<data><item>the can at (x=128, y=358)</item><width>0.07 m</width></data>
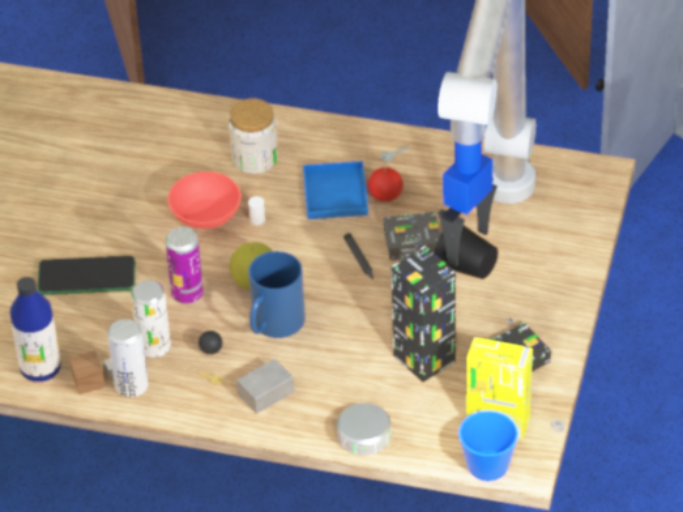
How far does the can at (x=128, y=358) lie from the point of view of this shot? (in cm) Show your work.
Actual span ~ 7.0 cm (given)
Edge pixels: (111, 360), (143, 355)
Span in pixels = sqrt((143 - 111)**2 + (360 - 355)**2) = 32 px
Focal length ~ 2670 px
Distance = focal length * actual span / span in pixels = 2670 * 7.0 / 32 = 584.1 cm
